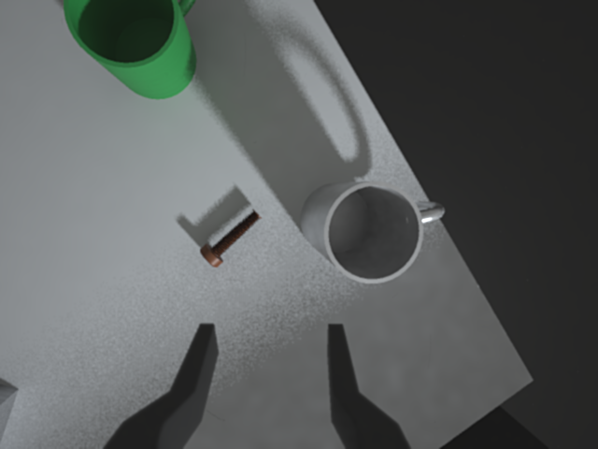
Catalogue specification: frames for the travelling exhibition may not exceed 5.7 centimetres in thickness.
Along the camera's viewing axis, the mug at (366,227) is 38 centimetres out.
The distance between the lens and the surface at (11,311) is 34.7 centimetres.
